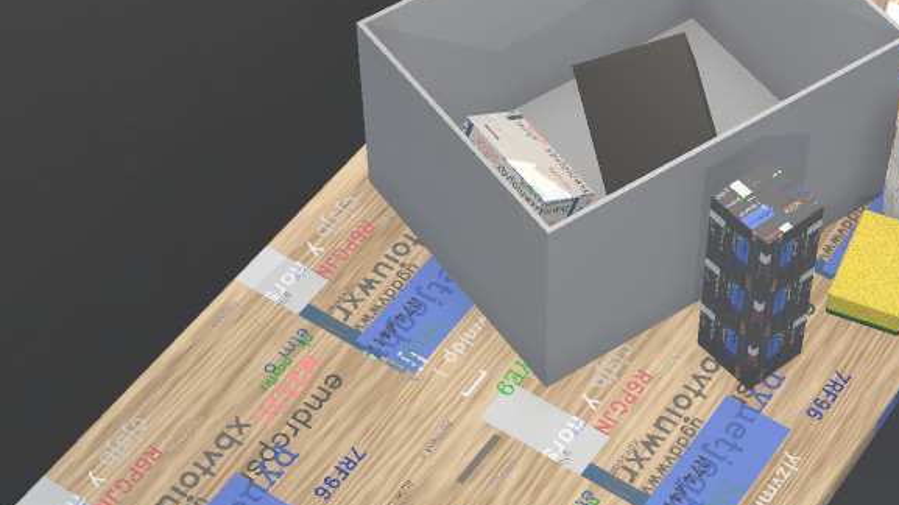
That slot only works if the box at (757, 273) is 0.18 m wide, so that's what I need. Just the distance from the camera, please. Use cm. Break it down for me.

True size ≈ 9.4 cm
Opposite edges: (704, 266), (810, 282)
Size in pixels = √((810 − 704)² + (282 − 266)²) = 107 px
Focal length ≈ 2220 px
Distance from the camera = focal length × true size ÷ size in pixels = 2220 × 9.4 ÷ 107 = 195.0 cm
